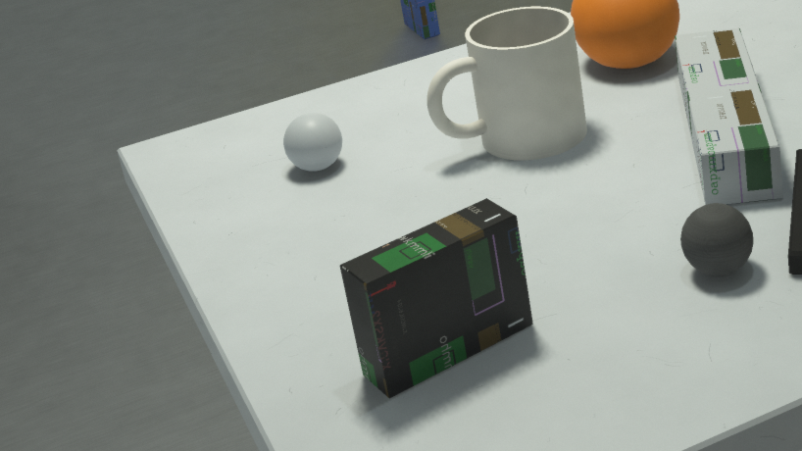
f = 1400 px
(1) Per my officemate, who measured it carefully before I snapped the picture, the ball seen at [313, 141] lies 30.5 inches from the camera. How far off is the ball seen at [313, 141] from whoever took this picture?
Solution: 30.5 inches
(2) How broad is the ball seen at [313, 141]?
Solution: 1.3 inches
